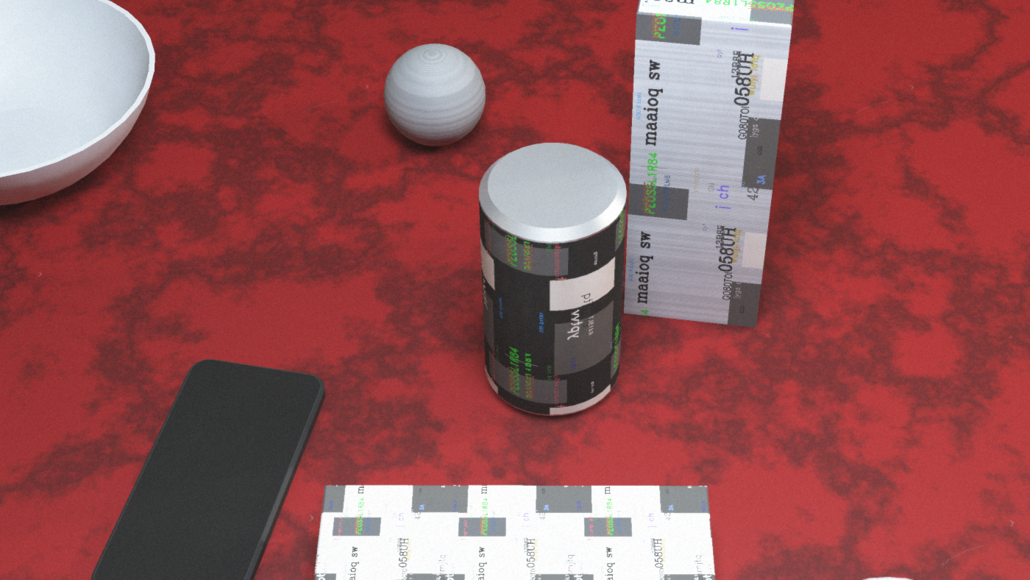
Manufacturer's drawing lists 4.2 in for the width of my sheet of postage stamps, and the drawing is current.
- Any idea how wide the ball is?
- 2.2 in
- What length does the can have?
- Estimated 5.2 in.
